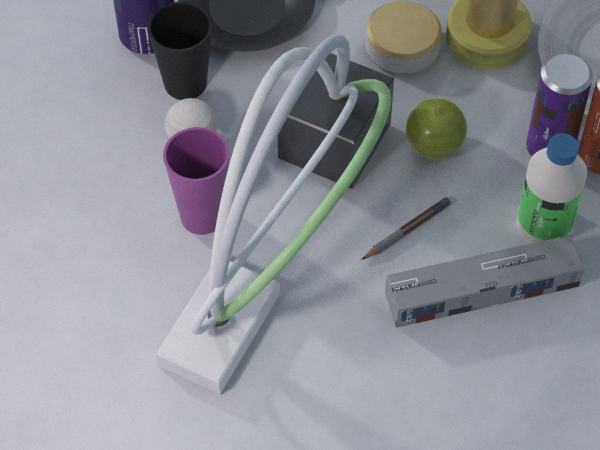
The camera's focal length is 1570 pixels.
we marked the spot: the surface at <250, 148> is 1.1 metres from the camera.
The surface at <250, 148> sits 1.1 metres from the camera.
